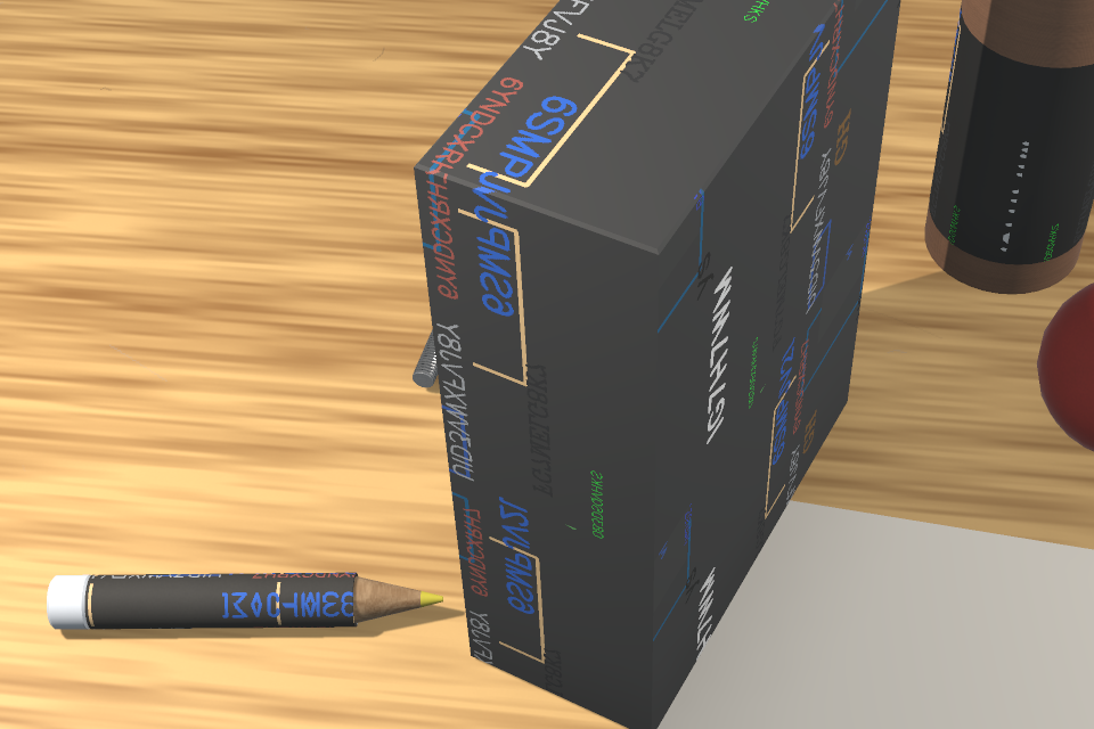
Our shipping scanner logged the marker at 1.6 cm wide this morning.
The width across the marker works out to 1.6 cm.
